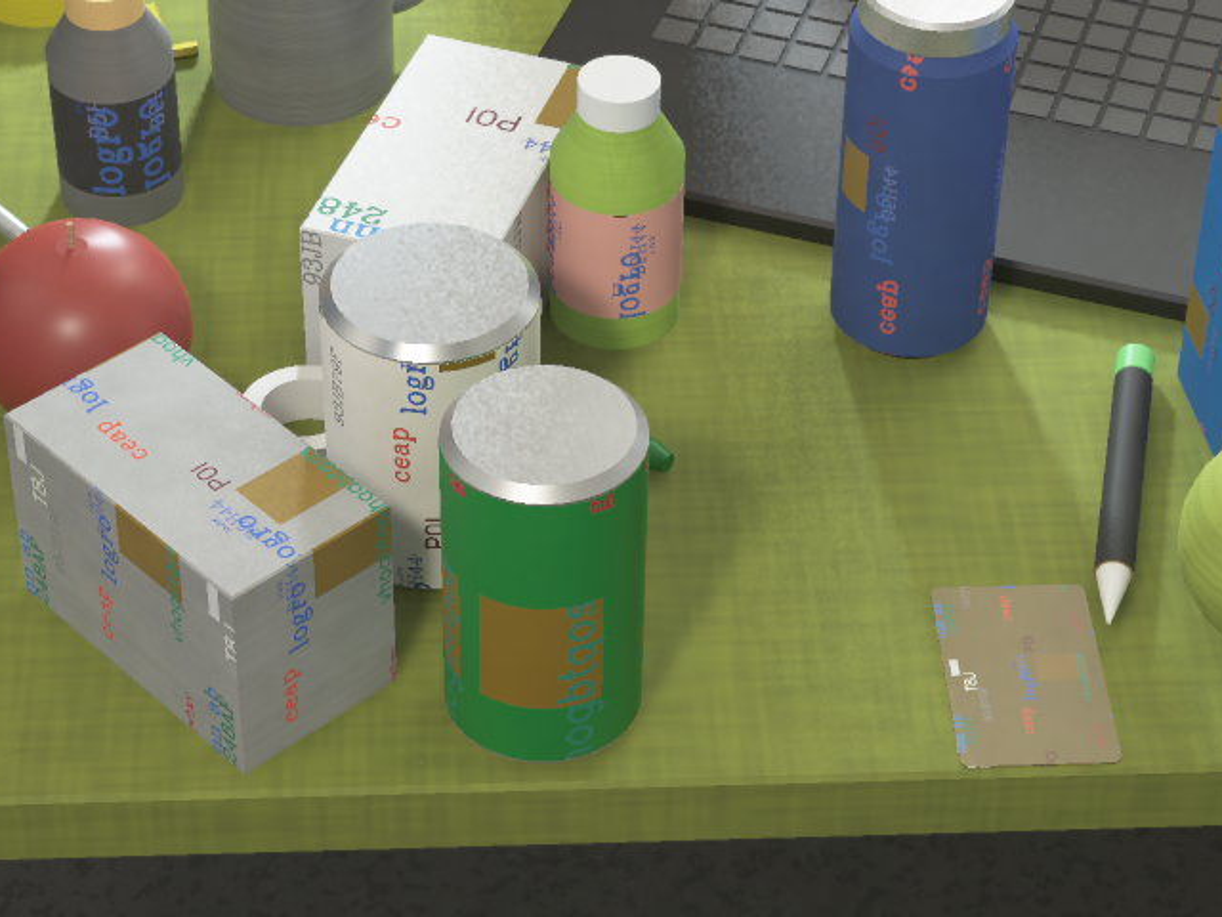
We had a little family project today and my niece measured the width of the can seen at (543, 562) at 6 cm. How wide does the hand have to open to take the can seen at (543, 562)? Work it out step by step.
Physical span = 6.0 cm (given)
So the width is 6.0 cm.
